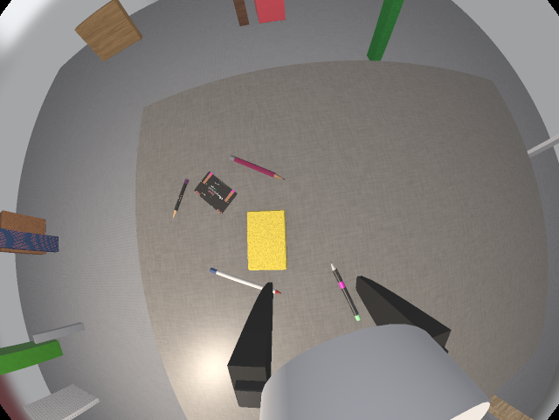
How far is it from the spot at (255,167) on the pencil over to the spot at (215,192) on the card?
0.099 m
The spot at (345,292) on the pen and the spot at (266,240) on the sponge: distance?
0.18 m
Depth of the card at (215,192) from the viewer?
0.426 m
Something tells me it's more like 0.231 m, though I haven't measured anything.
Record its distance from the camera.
0.426 m
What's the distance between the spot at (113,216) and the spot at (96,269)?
0.495 m
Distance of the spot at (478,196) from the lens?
0.383 m
